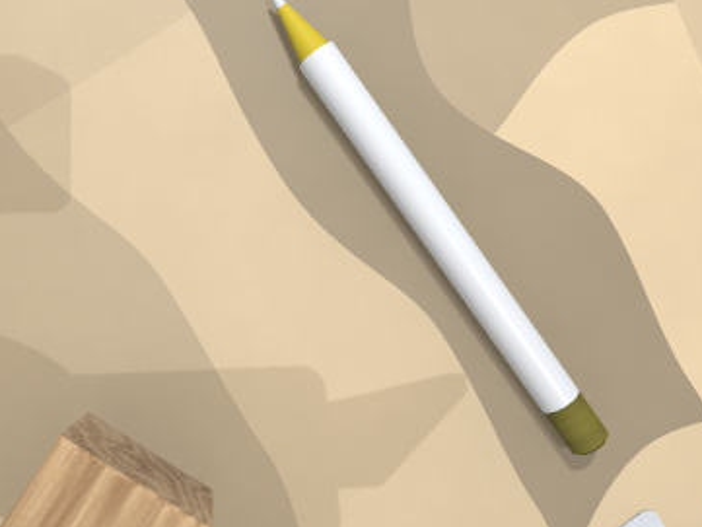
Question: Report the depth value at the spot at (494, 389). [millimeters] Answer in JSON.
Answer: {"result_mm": 185}

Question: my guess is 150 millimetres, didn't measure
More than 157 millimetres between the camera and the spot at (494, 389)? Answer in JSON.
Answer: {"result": true}

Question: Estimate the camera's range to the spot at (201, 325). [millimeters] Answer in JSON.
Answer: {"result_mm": 172}

